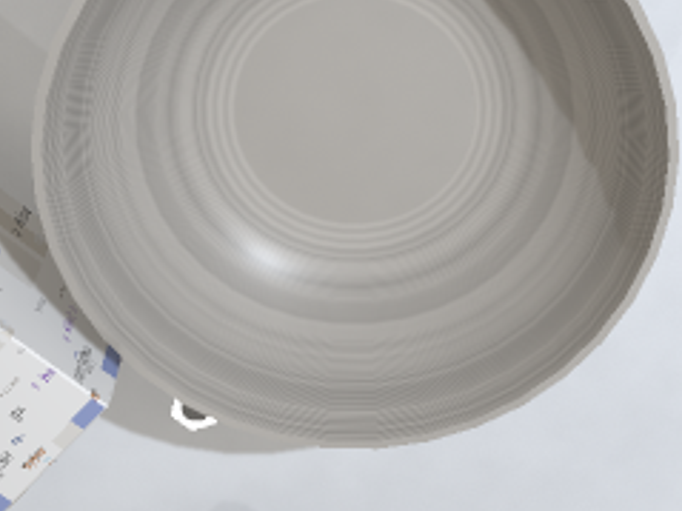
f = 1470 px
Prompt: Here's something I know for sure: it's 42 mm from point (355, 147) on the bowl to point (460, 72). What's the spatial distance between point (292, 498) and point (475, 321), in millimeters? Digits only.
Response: 112

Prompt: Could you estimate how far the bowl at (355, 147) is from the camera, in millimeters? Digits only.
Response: 479

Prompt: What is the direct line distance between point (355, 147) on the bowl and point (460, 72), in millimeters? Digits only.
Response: 42

